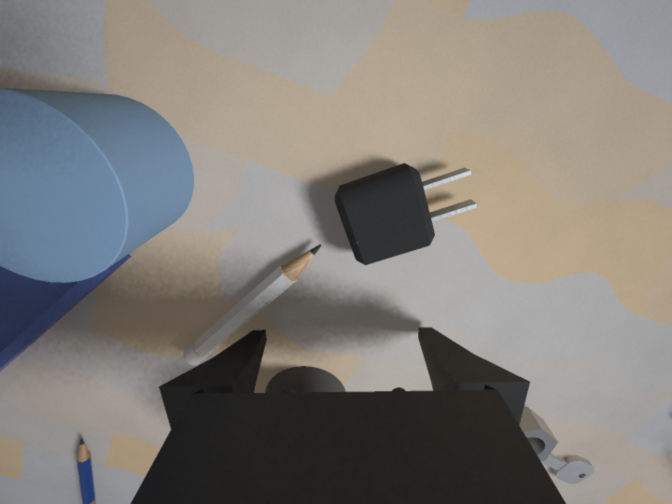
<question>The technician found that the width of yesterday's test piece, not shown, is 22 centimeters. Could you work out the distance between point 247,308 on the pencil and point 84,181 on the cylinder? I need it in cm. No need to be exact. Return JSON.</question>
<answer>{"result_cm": 8}</answer>
